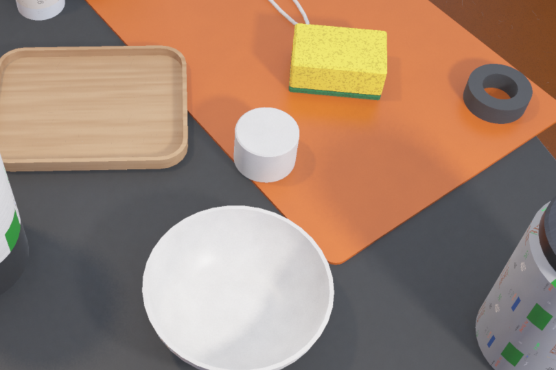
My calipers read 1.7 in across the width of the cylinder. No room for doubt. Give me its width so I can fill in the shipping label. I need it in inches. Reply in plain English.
I'll go with the given 1.7 in.

